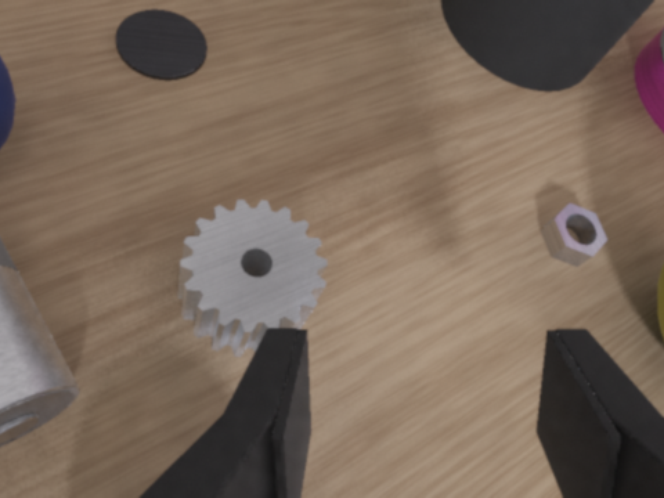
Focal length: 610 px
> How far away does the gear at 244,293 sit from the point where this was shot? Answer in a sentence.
The camera sees the gear at 244,293 at a depth of 13.5 cm.
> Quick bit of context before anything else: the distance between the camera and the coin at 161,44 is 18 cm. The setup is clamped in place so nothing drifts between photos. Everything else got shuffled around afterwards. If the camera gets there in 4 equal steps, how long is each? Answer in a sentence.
Going by the figure you gave, it's 4.5 cm.
